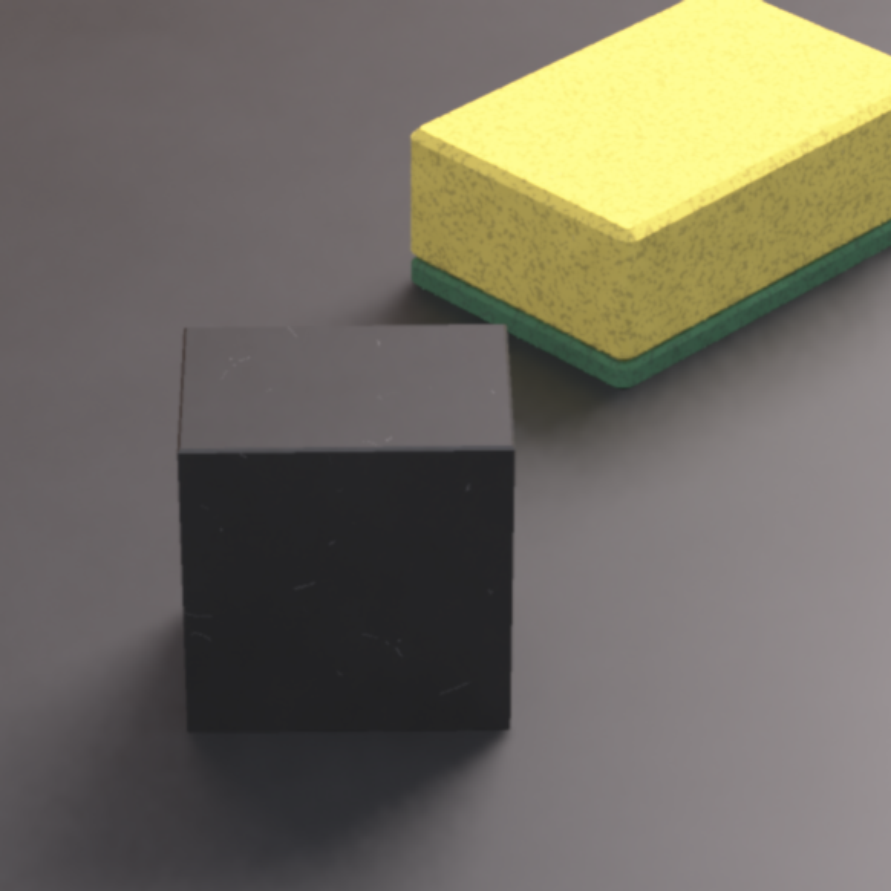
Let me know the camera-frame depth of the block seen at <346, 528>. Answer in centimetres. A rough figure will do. 73 centimetres, roughly.
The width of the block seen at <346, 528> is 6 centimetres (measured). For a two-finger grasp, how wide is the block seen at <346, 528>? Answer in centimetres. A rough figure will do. It's 6 centimetres, as stated.
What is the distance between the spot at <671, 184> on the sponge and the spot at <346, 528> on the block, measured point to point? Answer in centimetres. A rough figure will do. It comes to 15 centimetres.
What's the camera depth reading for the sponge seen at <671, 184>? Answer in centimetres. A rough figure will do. 87 centimetres from the camera.
